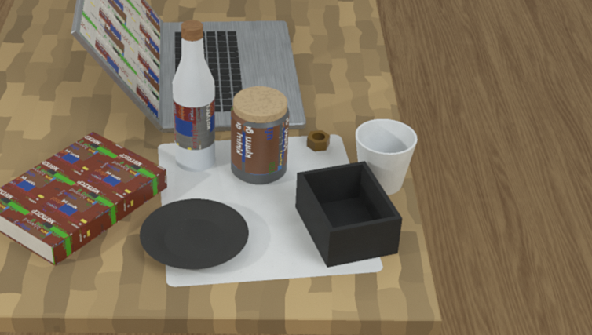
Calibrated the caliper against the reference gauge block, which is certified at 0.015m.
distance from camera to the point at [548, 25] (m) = 3.16
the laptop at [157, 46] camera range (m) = 1.72
